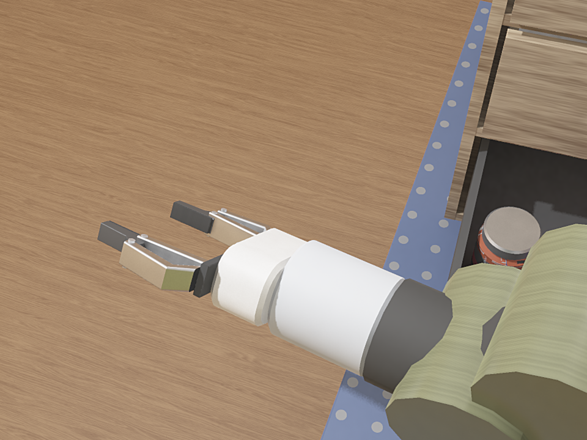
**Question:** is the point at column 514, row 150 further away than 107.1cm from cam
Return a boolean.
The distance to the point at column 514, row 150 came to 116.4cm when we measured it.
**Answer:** true

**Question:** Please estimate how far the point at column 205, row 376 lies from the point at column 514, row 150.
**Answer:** 114.9cm

